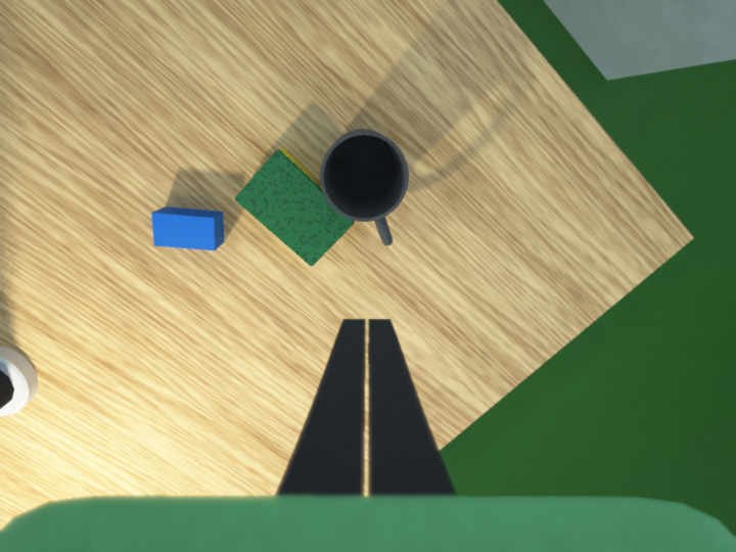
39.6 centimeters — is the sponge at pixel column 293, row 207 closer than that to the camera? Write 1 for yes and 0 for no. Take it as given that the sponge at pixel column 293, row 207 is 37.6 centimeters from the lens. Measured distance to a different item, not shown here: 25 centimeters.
1
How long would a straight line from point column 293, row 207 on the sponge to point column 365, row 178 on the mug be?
Approximately 7.1 centimeters
